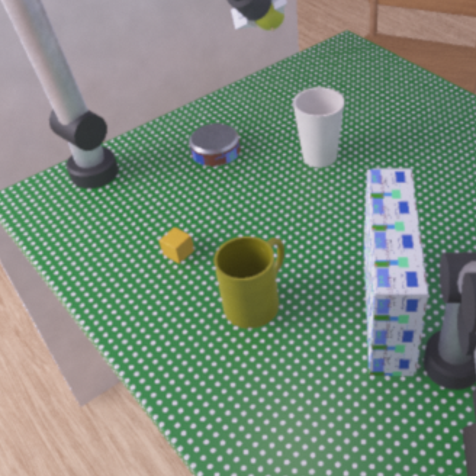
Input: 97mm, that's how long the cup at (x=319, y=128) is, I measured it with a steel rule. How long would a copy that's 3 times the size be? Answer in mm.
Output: That comes to 291mm.
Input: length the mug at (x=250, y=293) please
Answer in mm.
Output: The true length of the mug at (x=250, y=293), not its pixel size, is 90mm.
